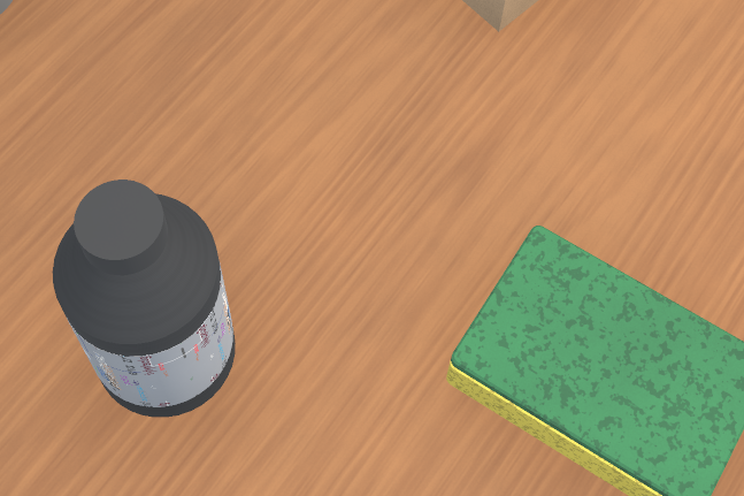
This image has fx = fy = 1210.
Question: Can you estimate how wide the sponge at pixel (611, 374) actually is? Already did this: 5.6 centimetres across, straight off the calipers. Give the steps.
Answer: Actual size = 5.6 cm (as stated)
So the width is 5.6 cm.
